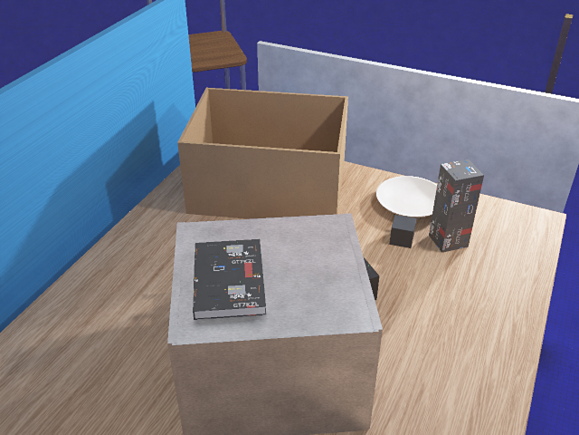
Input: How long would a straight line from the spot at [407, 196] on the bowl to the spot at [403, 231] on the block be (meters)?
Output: 0.22 m
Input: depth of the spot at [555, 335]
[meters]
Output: 2.412 m
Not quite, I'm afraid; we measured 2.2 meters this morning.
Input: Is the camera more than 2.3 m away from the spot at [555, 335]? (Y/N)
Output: N
